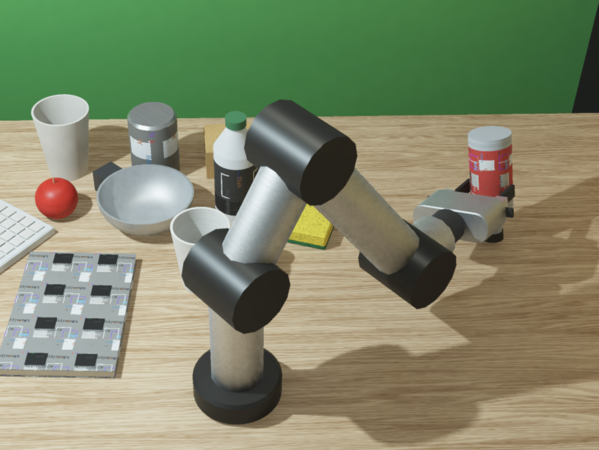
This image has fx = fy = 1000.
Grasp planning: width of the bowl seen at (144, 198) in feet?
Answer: The bowl seen at (144, 198) has a width of 0.5 ft.
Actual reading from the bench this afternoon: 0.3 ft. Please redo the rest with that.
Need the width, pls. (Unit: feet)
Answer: The width across the bowl seen at (144, 198) works out to 0.3 ft.
